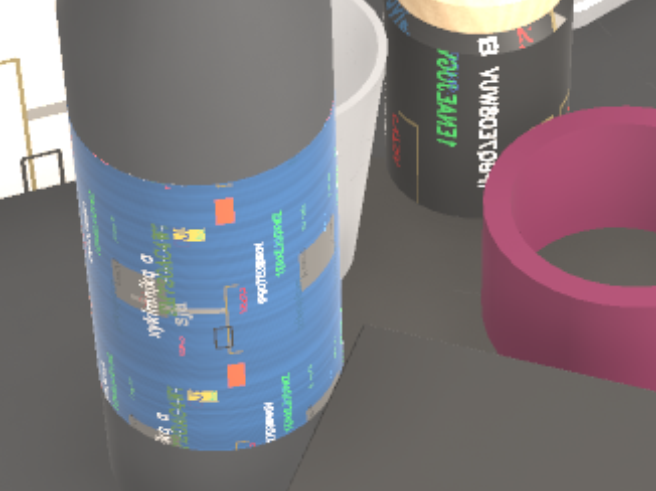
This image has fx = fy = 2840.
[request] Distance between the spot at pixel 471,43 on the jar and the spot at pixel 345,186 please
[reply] About 6.2cm.
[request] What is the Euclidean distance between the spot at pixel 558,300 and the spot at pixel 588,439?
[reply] Around 5.7cm.
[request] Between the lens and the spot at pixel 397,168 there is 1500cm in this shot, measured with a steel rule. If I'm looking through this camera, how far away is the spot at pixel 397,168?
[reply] That 1500cm doesn't fit this picture. I'd estimate 97.9cm.
